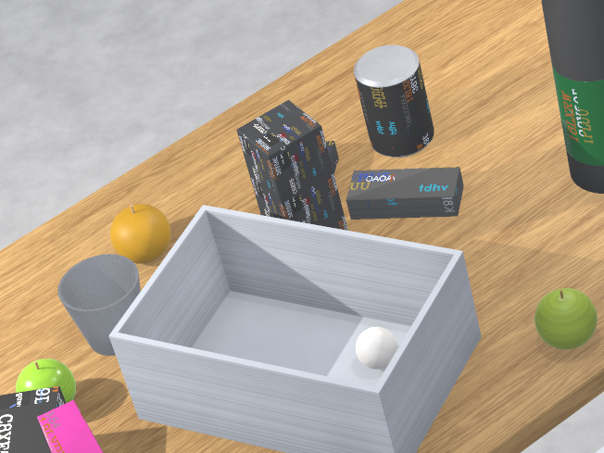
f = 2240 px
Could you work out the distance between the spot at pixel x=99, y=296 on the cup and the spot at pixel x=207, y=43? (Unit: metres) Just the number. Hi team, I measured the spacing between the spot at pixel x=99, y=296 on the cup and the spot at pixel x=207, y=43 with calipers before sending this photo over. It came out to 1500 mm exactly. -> 1.5
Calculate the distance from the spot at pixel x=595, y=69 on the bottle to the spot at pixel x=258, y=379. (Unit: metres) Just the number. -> 0.45
